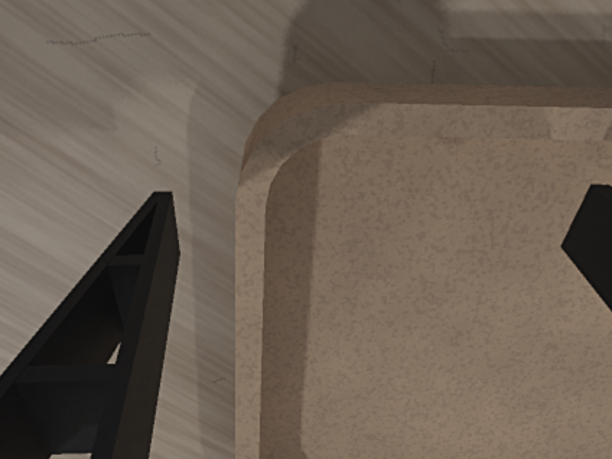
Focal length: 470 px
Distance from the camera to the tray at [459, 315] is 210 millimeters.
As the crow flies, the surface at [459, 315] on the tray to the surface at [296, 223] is 82 millimeters.
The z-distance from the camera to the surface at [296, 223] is 184 millimeters.
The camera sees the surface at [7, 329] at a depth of 203 millimeters.
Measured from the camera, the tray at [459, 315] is 210 millimeters away.
